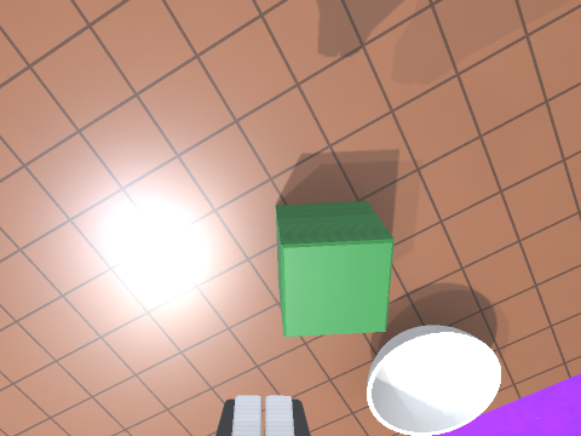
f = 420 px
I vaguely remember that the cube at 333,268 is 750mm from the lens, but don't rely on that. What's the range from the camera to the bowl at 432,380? 306mm.
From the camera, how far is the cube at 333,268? 206mm.
